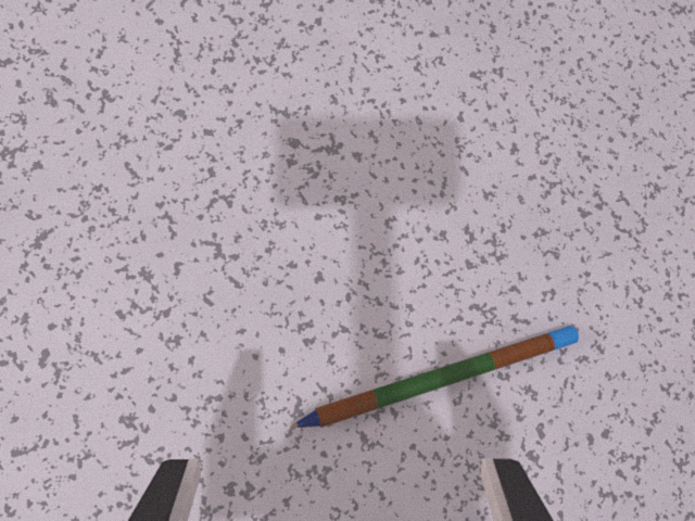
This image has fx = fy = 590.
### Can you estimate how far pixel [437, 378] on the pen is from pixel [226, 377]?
Approximately 0.078 meters.

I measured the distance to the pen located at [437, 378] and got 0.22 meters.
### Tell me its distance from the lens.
0.22 meters.

